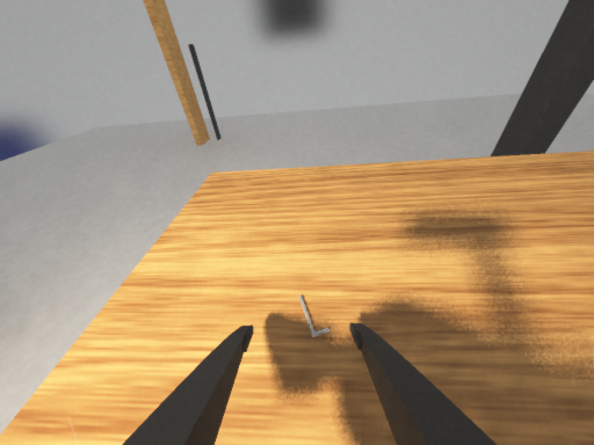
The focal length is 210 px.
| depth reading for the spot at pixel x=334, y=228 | 26 cm. |
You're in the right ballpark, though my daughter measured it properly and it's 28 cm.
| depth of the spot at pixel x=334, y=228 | 28 cm. |
